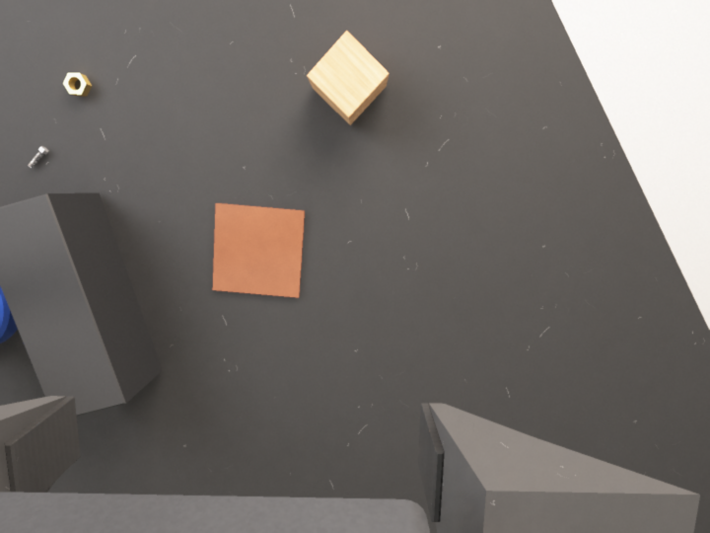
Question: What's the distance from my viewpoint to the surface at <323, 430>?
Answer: I'd say 424mm.

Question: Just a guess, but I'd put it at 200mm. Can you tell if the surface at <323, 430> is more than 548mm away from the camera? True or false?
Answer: false

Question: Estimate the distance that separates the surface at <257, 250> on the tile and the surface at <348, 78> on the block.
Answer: I get 159mm.

